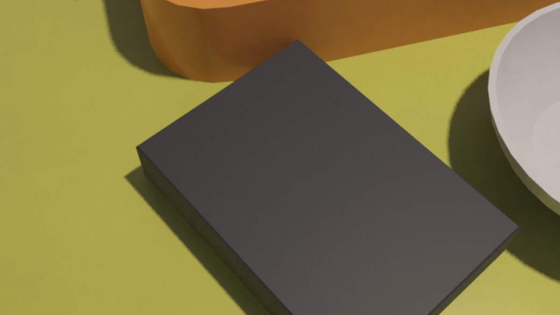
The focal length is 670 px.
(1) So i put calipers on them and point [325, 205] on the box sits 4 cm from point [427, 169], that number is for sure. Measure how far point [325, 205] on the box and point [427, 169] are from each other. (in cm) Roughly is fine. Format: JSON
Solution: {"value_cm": 4}
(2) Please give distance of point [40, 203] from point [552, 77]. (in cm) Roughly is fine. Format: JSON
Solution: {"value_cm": 21}
